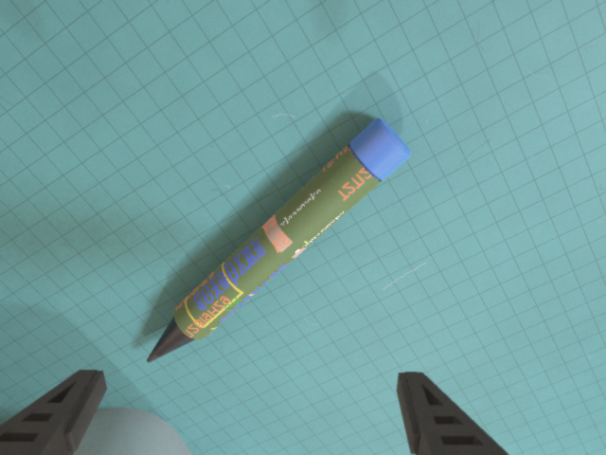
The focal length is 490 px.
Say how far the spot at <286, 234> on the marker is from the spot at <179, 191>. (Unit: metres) Approximately 0.047 metres
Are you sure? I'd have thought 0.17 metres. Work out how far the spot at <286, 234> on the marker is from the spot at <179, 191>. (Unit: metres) Approximately 0.047 metres
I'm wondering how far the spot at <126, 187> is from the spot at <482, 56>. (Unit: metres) Approximately 0.139 metres
